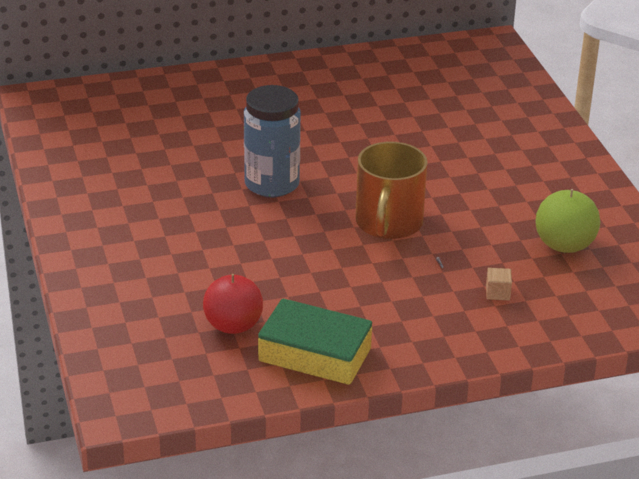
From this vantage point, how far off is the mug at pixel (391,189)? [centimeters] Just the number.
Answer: 186
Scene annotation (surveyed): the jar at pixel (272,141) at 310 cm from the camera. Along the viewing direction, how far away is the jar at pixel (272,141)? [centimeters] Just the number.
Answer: 310
